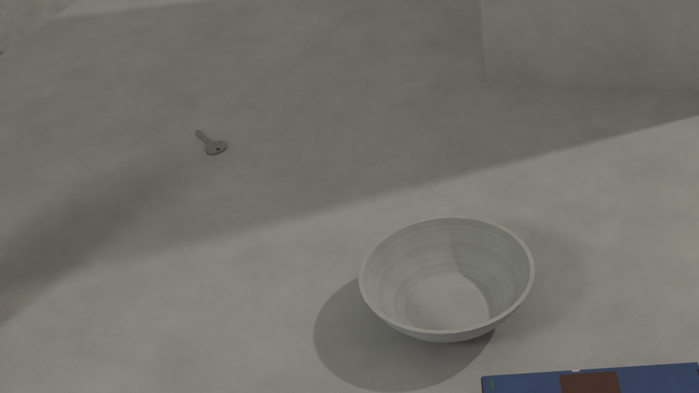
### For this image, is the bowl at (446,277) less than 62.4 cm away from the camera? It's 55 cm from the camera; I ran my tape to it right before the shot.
Yes.

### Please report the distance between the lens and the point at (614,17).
65.5 cm.

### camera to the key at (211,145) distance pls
69.6 cm.

